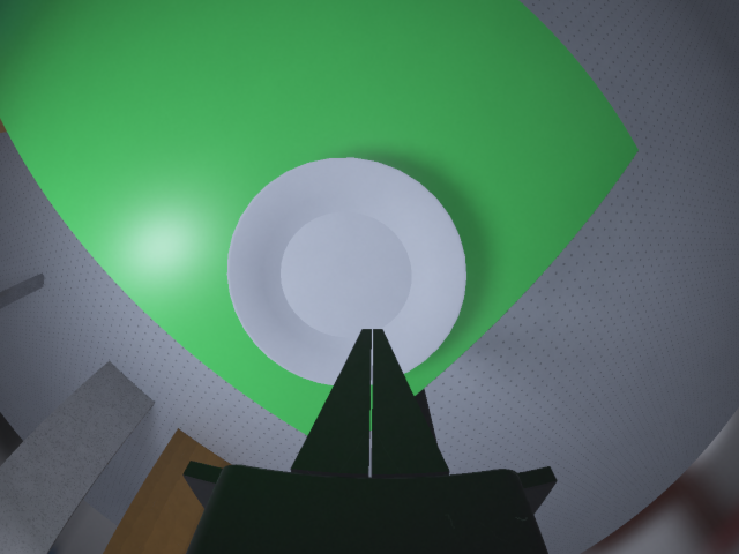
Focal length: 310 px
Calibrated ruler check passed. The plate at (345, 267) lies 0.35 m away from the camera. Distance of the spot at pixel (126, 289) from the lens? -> 0.365 m from the camera.
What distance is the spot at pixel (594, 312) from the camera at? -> That's 1.246 m.
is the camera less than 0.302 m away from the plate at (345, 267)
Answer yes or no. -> No
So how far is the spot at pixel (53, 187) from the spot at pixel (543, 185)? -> Straight line: 0.751 m.
